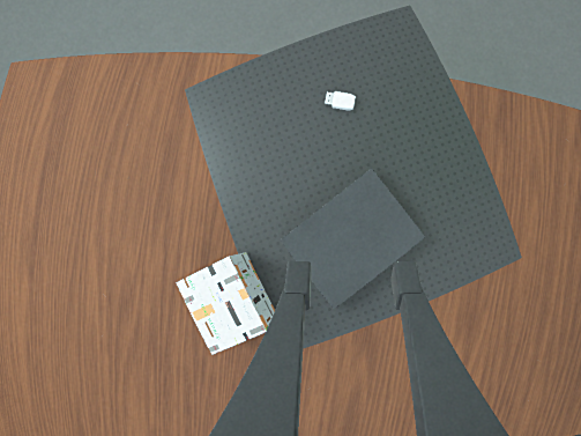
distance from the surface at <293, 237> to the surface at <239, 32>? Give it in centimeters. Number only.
116
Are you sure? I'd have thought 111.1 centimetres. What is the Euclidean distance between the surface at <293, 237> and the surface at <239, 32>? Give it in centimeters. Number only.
116
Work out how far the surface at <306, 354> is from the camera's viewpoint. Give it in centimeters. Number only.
41.2
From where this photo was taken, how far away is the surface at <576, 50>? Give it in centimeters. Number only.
108.1
